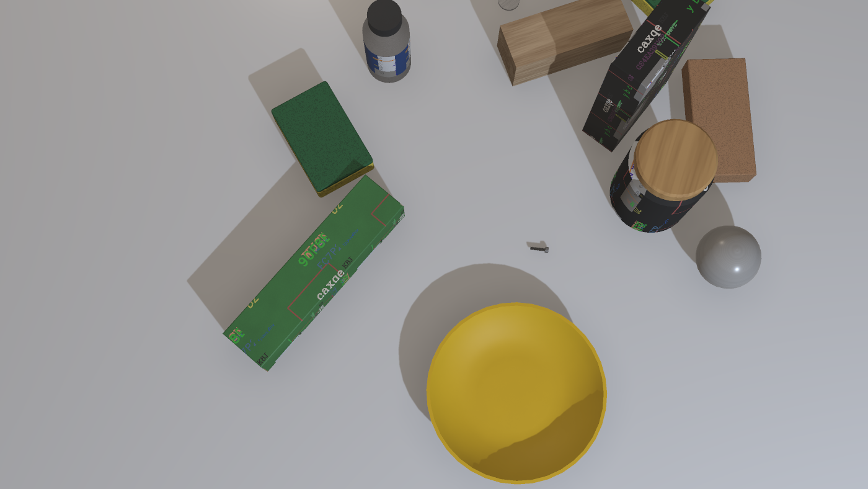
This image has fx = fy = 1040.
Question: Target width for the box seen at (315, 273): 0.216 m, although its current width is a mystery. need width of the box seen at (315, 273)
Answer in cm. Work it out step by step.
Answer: Distance ≈ 92.3 cm
Opposite edges: (294, 253), (337, 291)
Size in the image = sqrt((337 - 294)^2 + (291 - 253)^2) = 57 px
True size = distance * size in the image / focal length = 92.3 * 57 / 1040 = 5.1 cm
